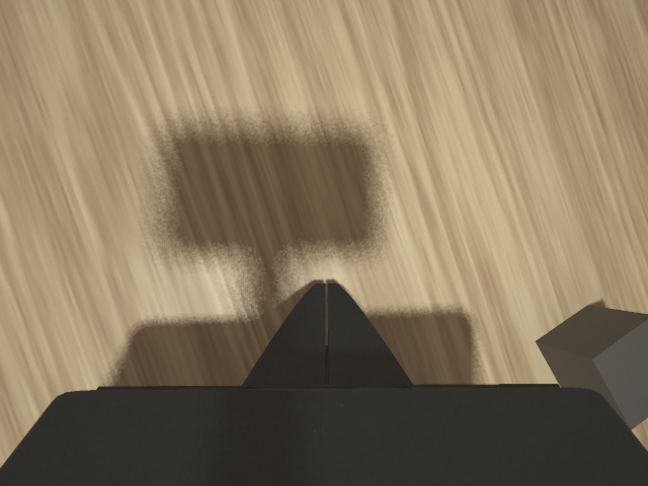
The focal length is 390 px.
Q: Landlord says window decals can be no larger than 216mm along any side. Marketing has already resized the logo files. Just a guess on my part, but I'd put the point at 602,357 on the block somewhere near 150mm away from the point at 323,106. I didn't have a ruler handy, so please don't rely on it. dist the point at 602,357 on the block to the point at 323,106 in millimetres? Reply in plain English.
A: Straight-line distance, the point at 602,357 on the block to the point at 323,106: 138mm.
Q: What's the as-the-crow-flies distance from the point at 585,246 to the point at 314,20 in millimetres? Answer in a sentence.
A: The distance from the point at 585,246 to the point at 314,20 is 150mm.
